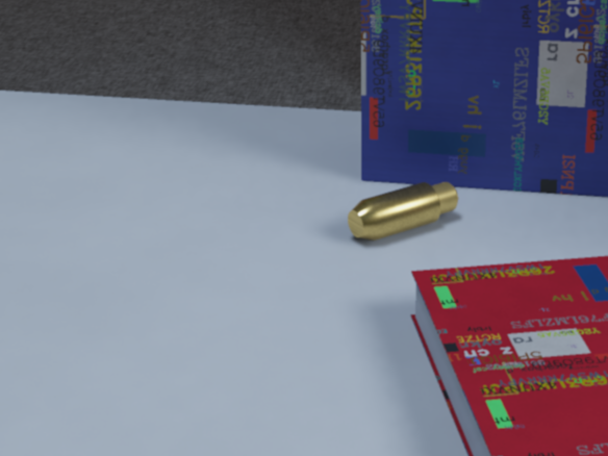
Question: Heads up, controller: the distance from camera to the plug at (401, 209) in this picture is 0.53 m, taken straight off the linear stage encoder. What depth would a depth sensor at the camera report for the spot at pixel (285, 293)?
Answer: 0.501 m

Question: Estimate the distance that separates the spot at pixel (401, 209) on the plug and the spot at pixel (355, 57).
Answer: 1.682 m

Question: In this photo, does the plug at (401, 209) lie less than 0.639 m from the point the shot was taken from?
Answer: yes

